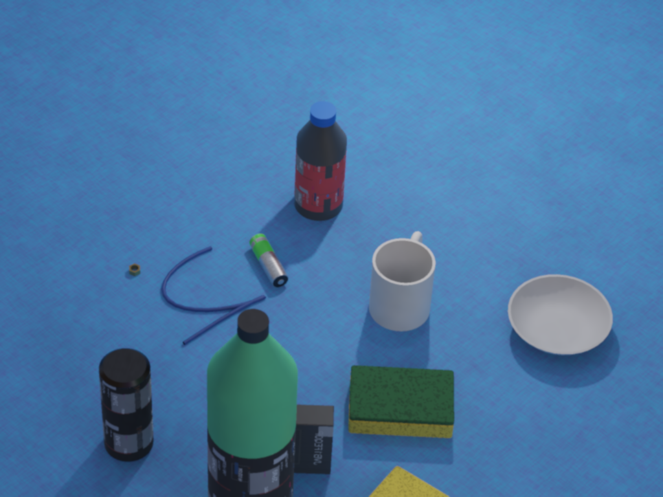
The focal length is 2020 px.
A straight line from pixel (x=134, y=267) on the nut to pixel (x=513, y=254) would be 0.44 m long.
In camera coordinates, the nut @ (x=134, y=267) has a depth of 2.34 m.
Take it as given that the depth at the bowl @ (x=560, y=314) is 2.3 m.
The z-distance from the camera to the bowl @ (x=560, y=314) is 2.3 m.
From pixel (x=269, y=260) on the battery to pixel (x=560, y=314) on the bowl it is 0.34 m.
